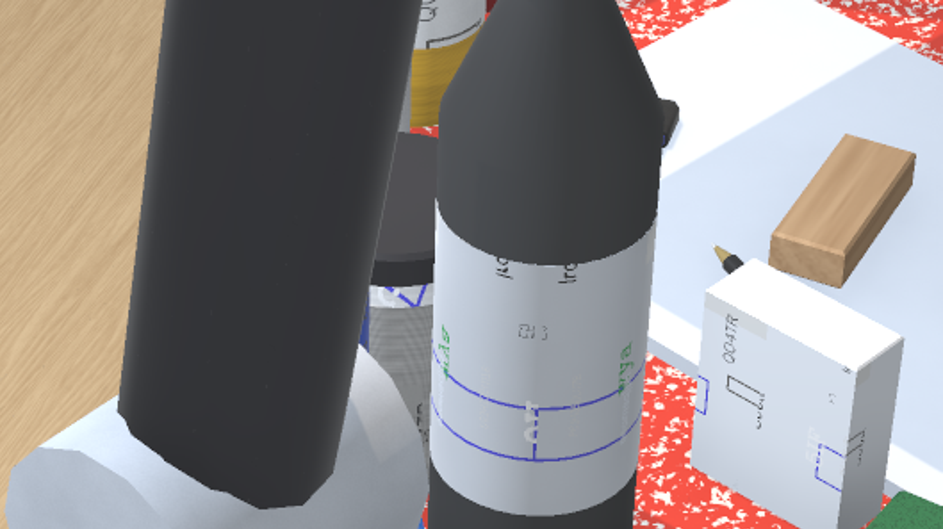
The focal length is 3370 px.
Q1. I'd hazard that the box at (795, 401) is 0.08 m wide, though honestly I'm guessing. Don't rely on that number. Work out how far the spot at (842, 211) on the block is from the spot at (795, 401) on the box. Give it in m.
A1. 0.17 m

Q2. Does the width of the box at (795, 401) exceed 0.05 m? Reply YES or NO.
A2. YES

